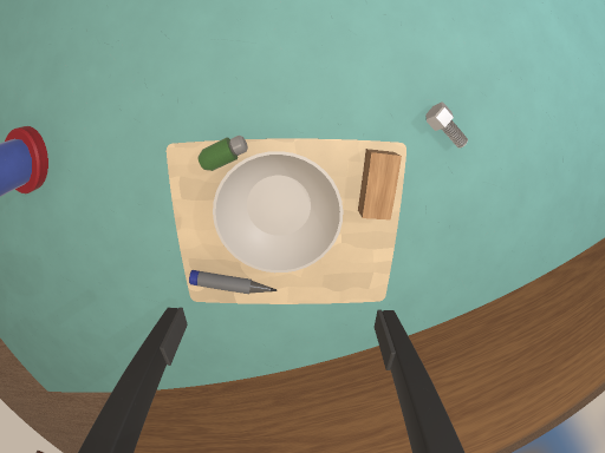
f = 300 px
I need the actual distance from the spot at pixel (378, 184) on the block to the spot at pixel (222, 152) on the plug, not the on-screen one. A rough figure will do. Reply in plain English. The spot at pixel (378, 184) on the block and the spot at pixel (222, 152) on the plug are 6in apart.
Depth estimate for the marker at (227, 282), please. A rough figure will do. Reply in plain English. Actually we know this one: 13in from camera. The camera is separated from the marker at (227, 282) by 13in.
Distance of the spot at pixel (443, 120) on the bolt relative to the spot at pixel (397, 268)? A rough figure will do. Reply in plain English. The distance from the spot at pixel (443, 120) on the bolt to the spot at pixel (397, 268) is 7in.
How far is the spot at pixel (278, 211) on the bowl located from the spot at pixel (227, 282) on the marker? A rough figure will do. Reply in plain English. The direct distance between the spot at pixel (278, 211) on the bowl and the spot at pixel (227, 282) on the marker works out to 4in.
